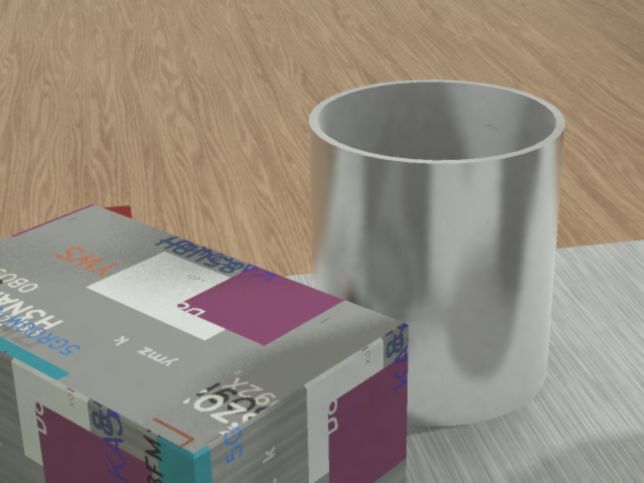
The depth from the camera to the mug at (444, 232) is 39.6 centimetres.
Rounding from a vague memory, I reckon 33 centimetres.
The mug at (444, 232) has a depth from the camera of 39.6 centimetres.
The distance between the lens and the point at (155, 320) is 29.7 centimetres.
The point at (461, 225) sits 39.5 centimetres from the camera.
